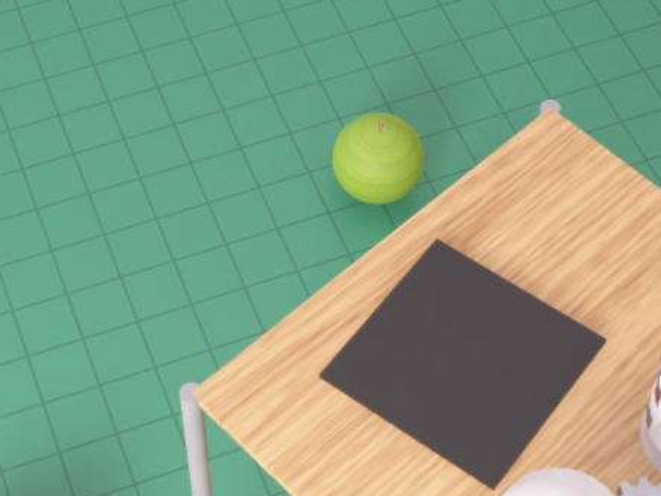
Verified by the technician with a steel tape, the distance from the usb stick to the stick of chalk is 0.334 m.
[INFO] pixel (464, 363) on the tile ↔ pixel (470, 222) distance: 0.084 m.
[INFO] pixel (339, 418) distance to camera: 0.717 m.
